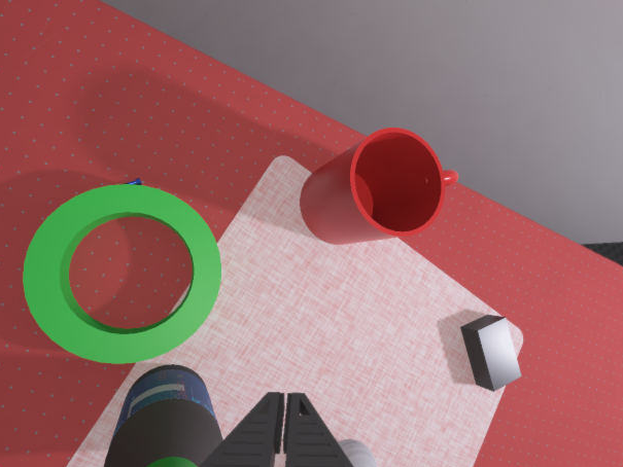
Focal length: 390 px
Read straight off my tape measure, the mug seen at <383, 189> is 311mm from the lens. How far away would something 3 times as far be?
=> 933mm
